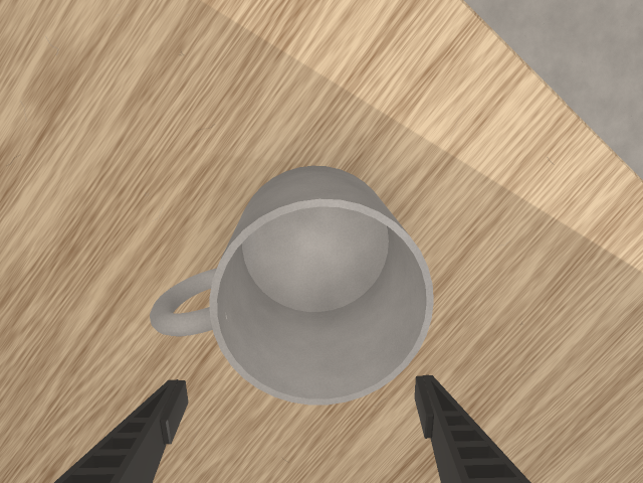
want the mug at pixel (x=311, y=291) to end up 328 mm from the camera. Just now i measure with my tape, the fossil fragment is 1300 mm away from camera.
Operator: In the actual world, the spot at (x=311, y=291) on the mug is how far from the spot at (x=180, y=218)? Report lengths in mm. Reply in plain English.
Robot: 86 mm
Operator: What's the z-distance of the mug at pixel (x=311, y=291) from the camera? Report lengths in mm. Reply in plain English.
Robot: I'd say 285 mm.
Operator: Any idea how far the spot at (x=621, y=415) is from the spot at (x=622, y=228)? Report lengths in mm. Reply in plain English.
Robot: They're about 141 mm apart.
